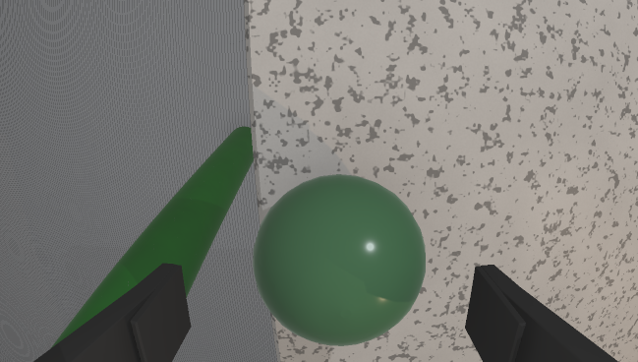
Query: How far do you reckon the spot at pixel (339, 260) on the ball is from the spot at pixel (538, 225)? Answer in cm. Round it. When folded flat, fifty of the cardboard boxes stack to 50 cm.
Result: 11
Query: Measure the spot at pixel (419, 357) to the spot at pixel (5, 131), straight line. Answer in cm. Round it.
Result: 143
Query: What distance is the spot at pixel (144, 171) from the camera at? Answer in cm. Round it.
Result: 108
